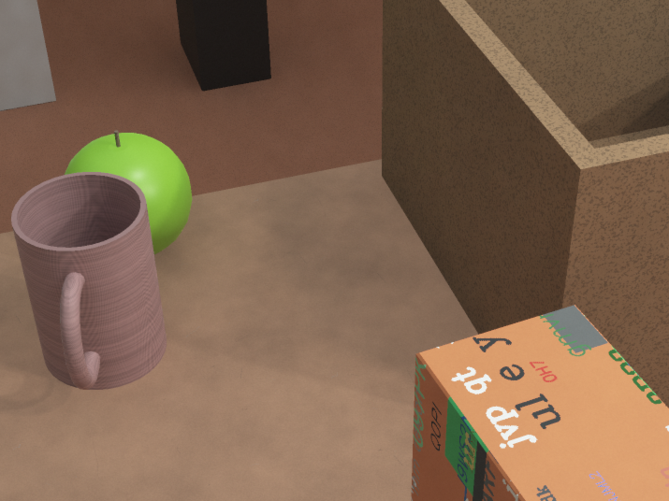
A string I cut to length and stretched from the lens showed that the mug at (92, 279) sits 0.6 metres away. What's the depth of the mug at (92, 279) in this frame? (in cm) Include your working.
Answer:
Depth = 60.0 cm (as stated)
Answer: 60.0 cm
